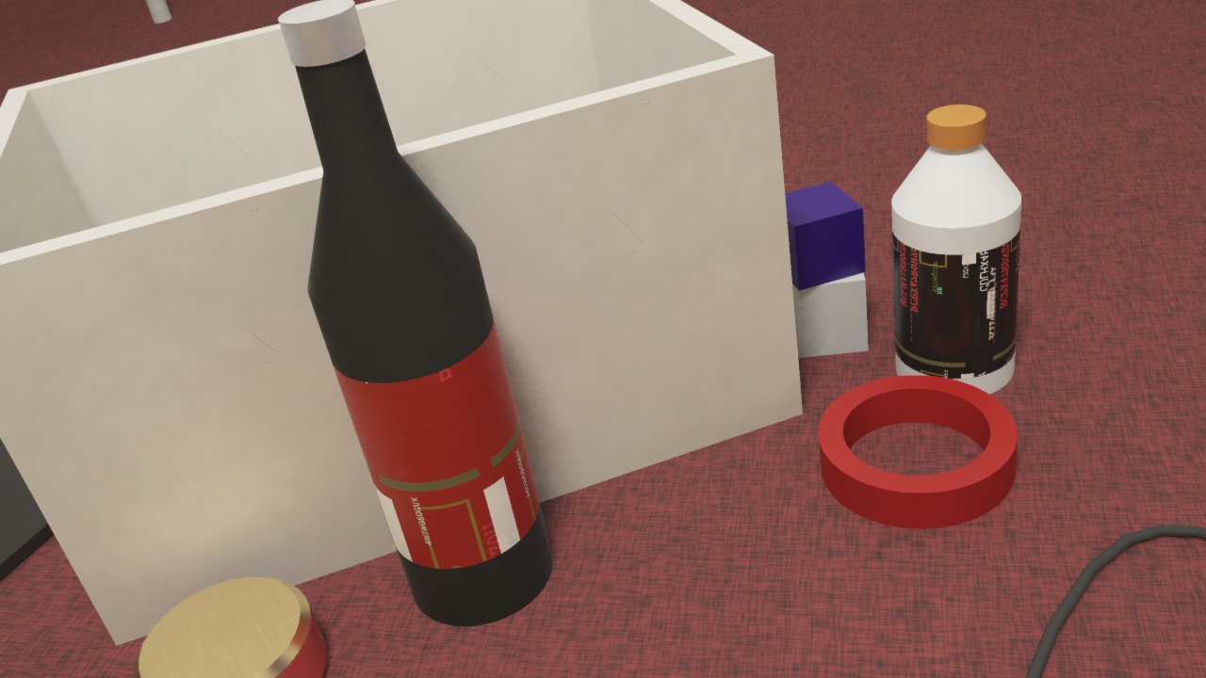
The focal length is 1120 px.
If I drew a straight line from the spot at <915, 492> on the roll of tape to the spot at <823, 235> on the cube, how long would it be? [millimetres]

179 mm

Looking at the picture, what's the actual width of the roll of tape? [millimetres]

98 mm

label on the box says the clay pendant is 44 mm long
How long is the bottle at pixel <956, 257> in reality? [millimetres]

156 mm

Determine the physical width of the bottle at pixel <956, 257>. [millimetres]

67 mm

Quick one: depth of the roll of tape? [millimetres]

559 mm

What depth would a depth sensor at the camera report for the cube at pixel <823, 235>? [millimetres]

670 mm

